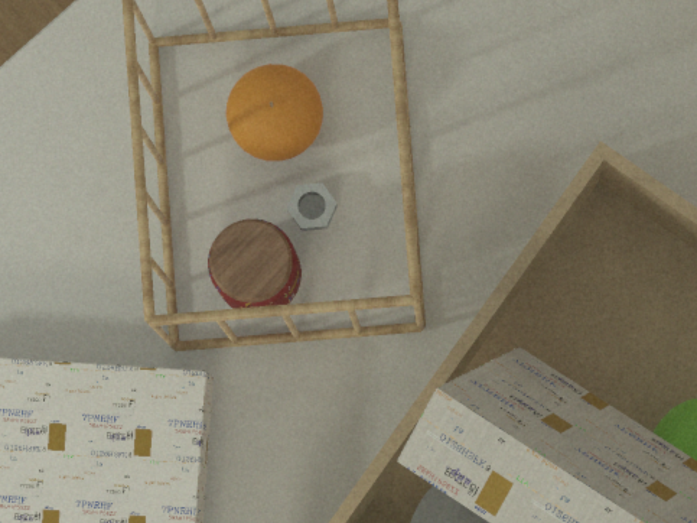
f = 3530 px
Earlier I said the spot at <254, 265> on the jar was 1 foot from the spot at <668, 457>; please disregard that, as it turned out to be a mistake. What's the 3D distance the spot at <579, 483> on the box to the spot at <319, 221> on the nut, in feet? 1.2
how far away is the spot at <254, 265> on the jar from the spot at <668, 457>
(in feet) 1.1
